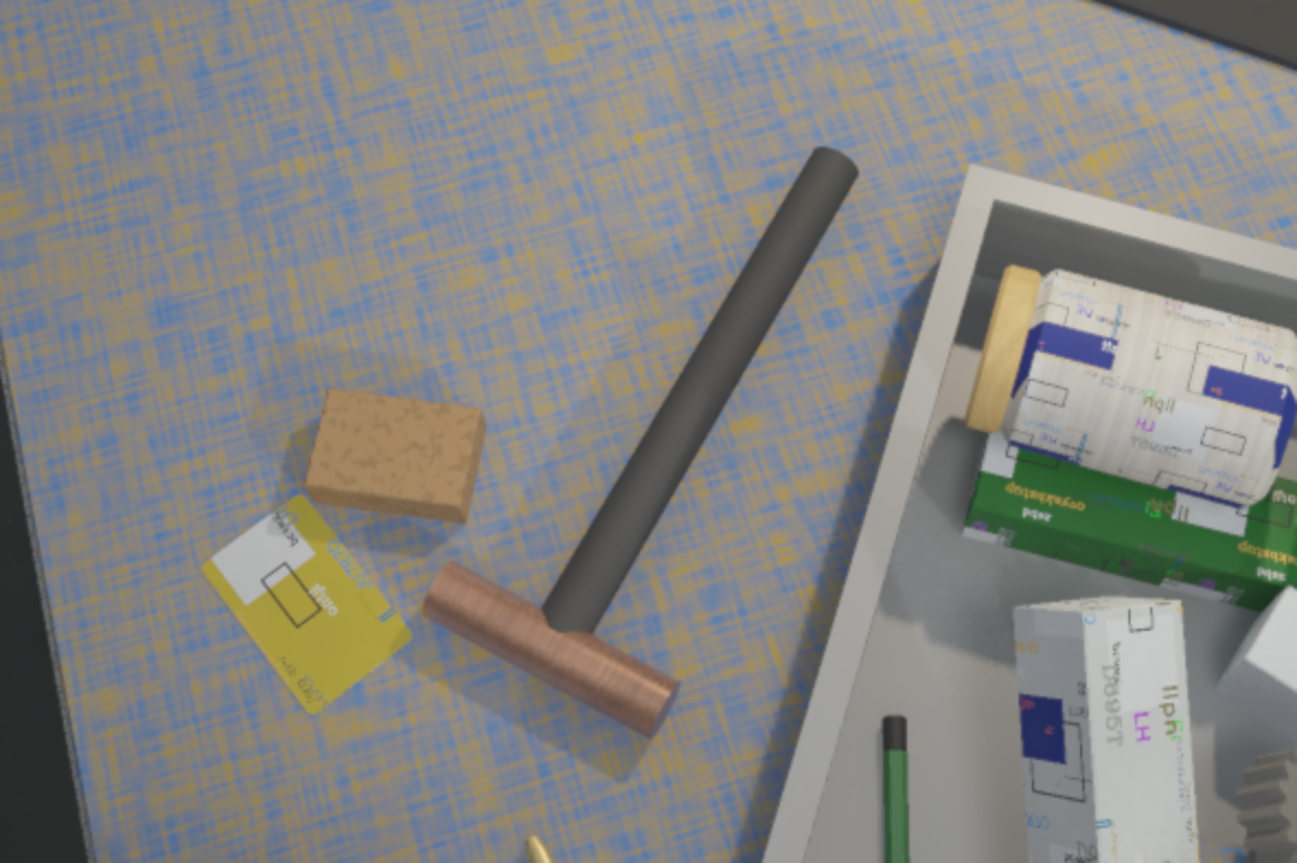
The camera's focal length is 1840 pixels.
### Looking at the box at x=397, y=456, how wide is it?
Looks like 4.9 cm.

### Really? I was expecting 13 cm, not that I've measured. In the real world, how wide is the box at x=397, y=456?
Probably around 4.9 cm.

